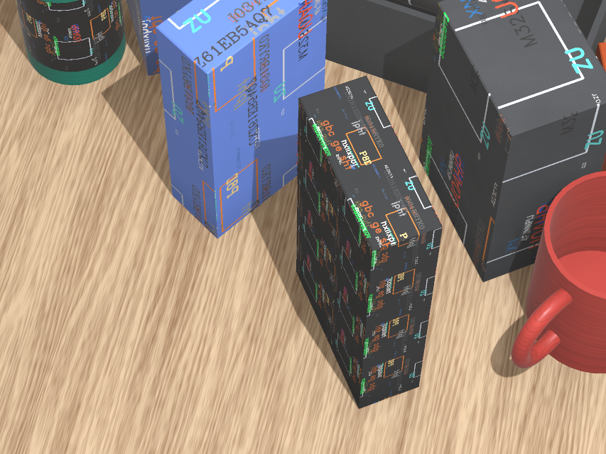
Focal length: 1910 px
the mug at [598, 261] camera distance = 112.2 cm.
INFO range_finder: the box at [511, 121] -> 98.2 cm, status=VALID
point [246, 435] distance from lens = 107 cm.
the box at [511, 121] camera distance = 98.2 cm.
